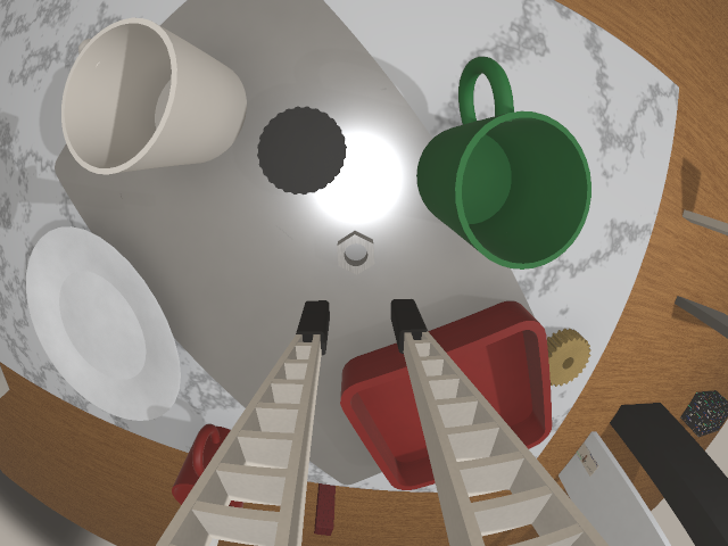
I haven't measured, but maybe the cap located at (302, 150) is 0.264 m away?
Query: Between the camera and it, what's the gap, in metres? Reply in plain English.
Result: In camera coordinates, the cap located at (302, 150) has a depth of 0.203 m.
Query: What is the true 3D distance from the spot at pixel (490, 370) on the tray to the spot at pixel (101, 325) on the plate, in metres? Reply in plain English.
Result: Taking depth into account, the spot at pixel (490, 370) on the tray and the spot at pixel (101, 325) on the plate are 0.386 m apart.
